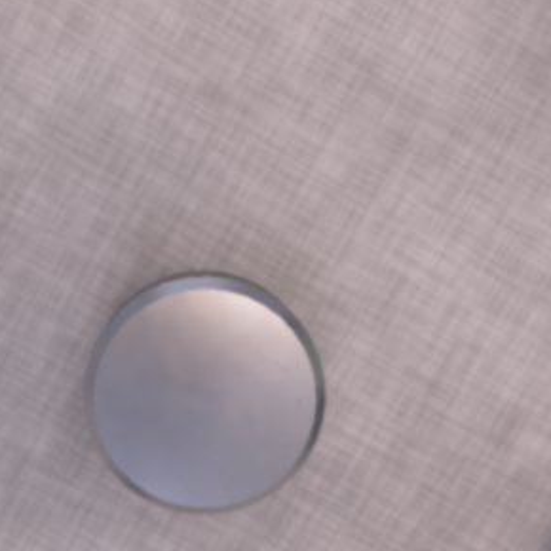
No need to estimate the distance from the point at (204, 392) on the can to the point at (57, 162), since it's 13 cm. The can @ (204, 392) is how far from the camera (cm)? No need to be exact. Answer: 36 cm
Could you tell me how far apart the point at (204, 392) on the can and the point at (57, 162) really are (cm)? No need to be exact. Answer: 13 cm
